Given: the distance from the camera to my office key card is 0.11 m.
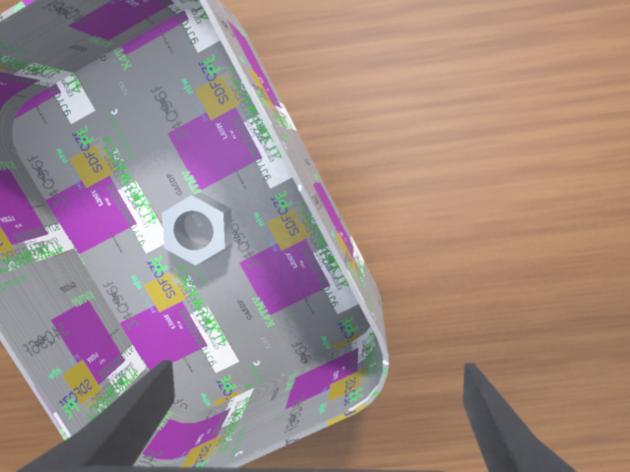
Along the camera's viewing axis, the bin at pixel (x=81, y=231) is 0.296 m out.
